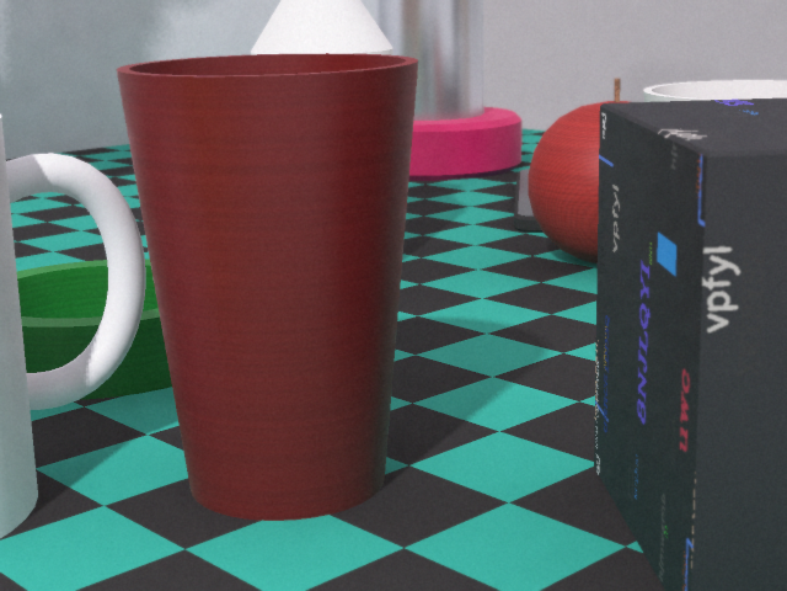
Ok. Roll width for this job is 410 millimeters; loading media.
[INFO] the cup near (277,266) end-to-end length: 123 millimeters
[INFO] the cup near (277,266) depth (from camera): 296 millimeters
